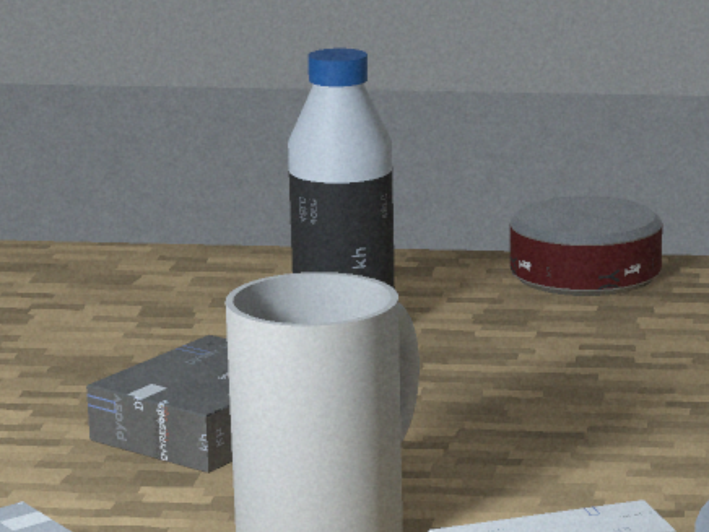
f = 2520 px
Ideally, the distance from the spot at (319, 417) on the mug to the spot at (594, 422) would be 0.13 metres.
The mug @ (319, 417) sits 1.021 metres from the camera.
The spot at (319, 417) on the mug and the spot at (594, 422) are 0.217 metres apart.
